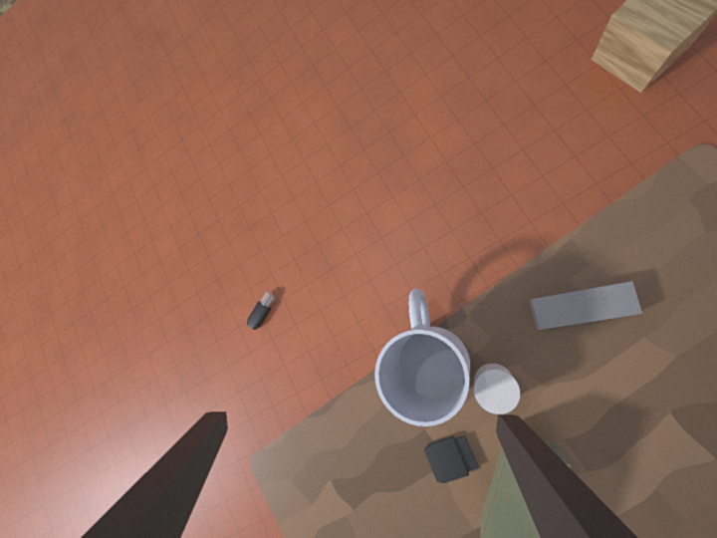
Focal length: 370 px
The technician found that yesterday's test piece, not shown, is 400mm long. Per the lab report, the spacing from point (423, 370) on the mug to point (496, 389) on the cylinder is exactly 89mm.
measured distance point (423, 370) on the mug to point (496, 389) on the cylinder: 89mm
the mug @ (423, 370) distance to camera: 431mm
